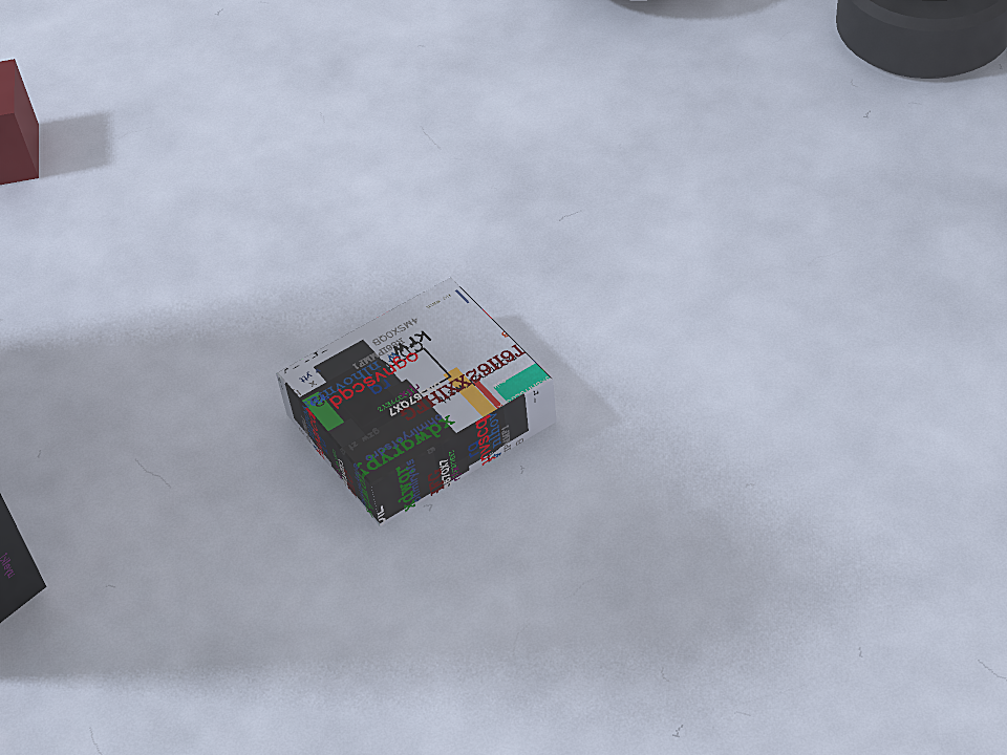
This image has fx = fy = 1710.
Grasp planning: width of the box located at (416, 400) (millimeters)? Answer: 89 mm
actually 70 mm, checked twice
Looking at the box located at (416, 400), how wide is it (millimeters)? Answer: 70 mm
